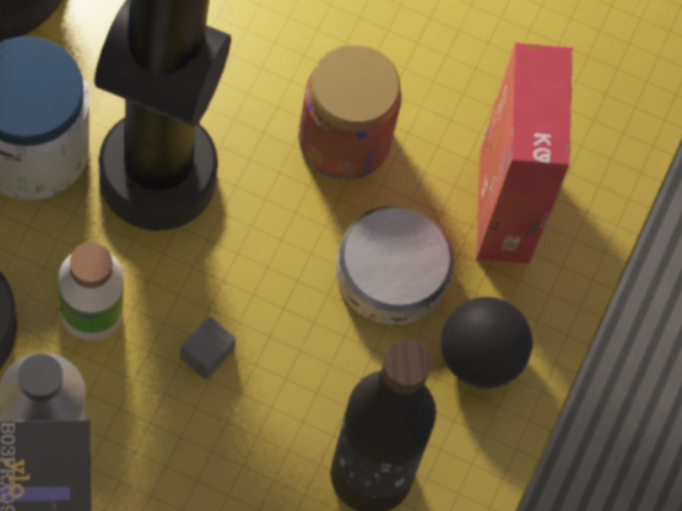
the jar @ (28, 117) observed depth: 1.76 m
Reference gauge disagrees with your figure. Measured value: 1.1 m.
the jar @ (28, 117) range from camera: 1.1 m
